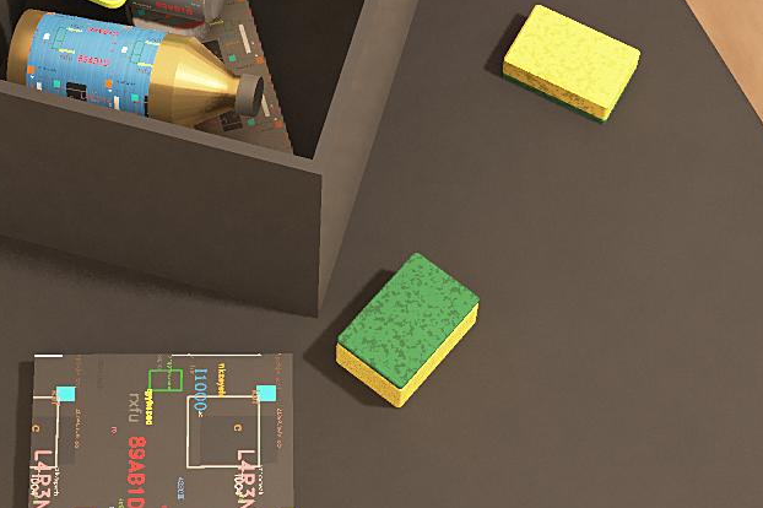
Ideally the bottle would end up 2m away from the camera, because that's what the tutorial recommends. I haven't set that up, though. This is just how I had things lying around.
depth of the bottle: 1.78m
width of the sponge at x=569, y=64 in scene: 0.06m
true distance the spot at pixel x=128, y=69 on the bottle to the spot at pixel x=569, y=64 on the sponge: 0.34m
